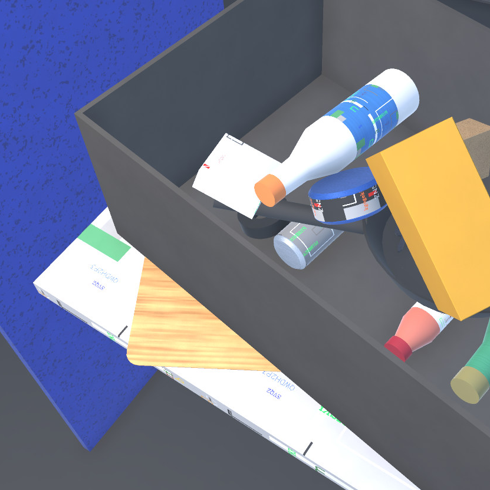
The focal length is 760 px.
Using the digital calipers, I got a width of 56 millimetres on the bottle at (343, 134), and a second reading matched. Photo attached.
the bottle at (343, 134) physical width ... 56 millimetres
